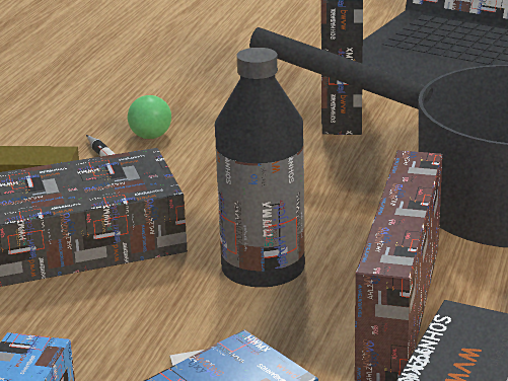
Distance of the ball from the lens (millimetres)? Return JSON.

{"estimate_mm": 1150}

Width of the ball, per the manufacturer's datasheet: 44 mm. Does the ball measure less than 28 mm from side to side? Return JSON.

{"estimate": false}

